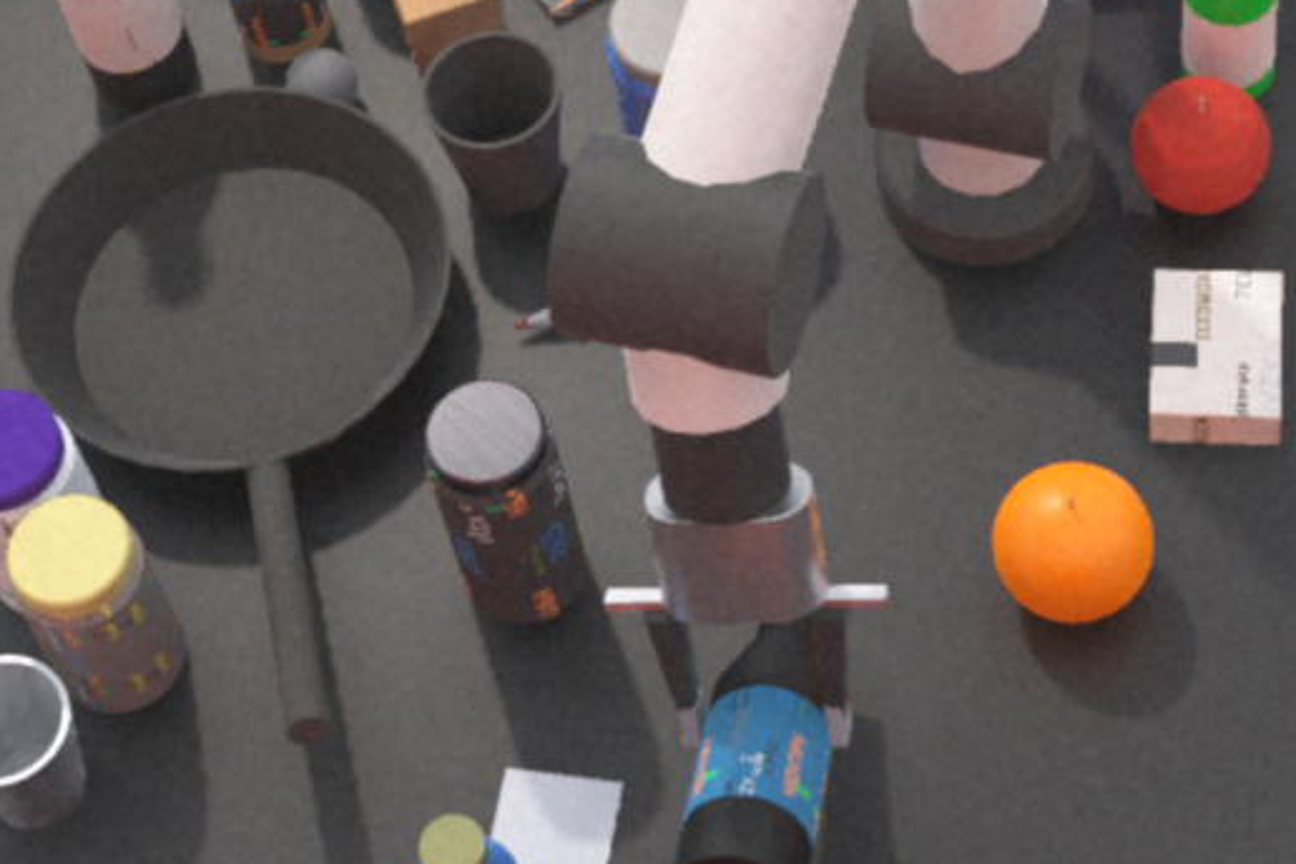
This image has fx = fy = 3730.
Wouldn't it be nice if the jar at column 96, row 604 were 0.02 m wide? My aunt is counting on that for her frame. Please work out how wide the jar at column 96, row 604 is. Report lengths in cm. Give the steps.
Depth: about 181.8 cm
Edge pixels: (35, 634), (154, 574)
Apparent size = sqrt((154 - 35)^2 + (634 - 574)^2) = 133 px
Real size = depth * apparent size / focal length = 181.8 * 133 / 3730 = 6.5 cm
